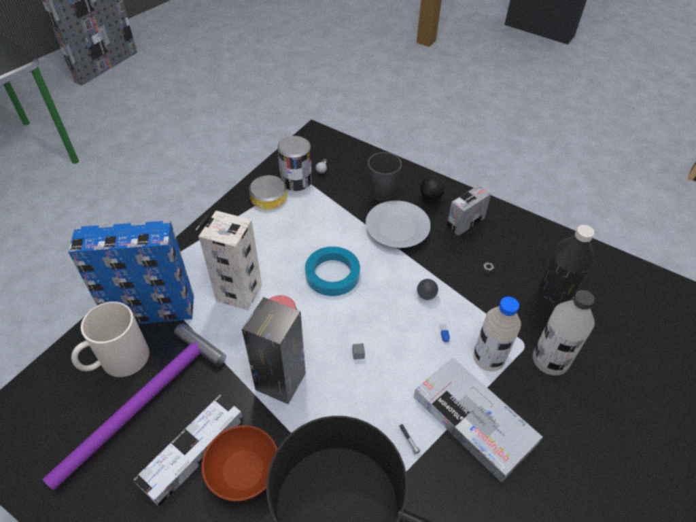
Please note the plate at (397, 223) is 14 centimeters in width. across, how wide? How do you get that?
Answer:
True span = 14.0 cm, as given
There's nothing to calculate: the width is 14.0 cm.
